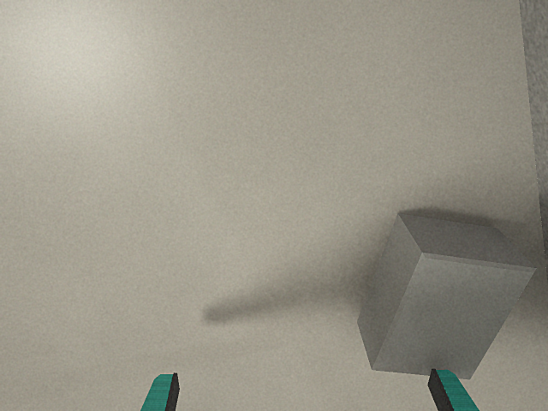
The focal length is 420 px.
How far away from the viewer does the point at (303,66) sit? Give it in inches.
Roughly 3.4 inches.

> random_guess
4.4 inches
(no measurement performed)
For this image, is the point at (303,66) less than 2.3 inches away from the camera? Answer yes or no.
no

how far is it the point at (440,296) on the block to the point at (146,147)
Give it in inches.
Estimated: 2.9 inches.

